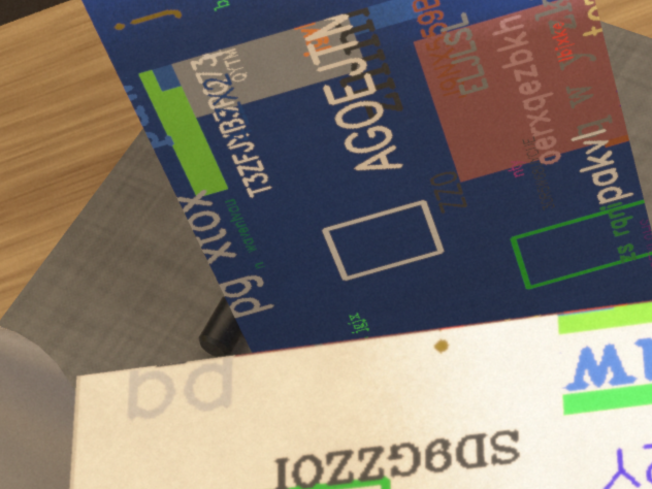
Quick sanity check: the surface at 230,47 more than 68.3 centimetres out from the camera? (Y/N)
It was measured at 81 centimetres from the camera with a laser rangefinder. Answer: Y
